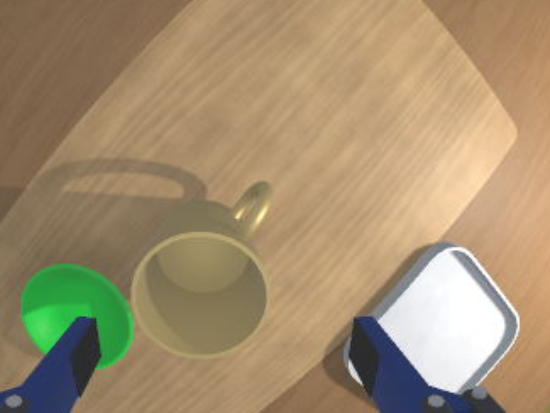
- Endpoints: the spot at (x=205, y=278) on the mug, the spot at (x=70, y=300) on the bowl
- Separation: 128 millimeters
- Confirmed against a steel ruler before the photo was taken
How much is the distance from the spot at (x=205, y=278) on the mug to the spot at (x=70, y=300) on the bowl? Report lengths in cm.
12.8 cm

